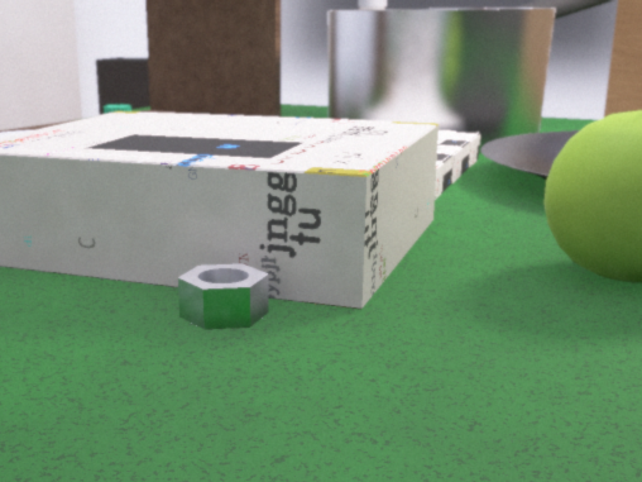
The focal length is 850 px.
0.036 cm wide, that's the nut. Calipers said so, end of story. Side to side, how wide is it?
That 0.036 cm doesn't fit this picture. I'd estimate 0.036 m.
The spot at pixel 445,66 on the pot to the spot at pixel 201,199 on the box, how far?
0.402 m
